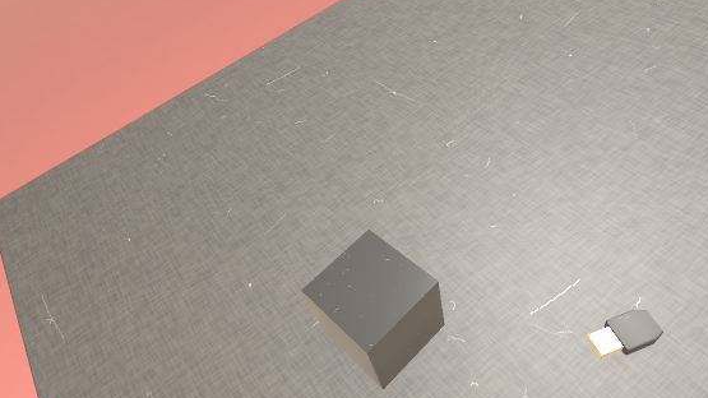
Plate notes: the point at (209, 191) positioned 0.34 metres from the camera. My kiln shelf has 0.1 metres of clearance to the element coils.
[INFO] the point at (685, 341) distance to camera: 0.225 metres
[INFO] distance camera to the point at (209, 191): 0.34 metres
